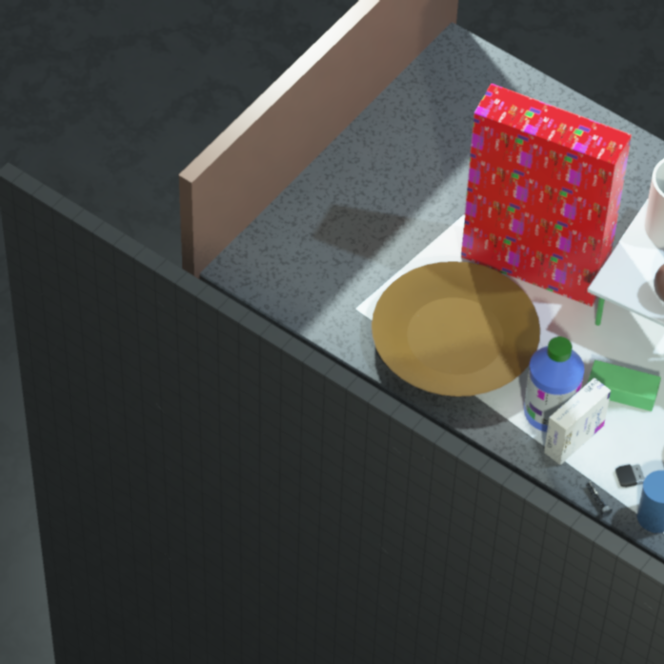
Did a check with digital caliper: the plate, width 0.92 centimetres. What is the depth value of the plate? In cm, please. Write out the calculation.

0.92 centimetres can't be right, so I'll go by the picture.
True size ≈ 21.3 cm
Edges: (372, 328), (539, 328)
Size in the image = 539 - 372 = 167 px
Focal length ≈ 2750 px
Distance = focal length · true size / size in the image = 2750 · 21.3 / 167 = 350.7 cm
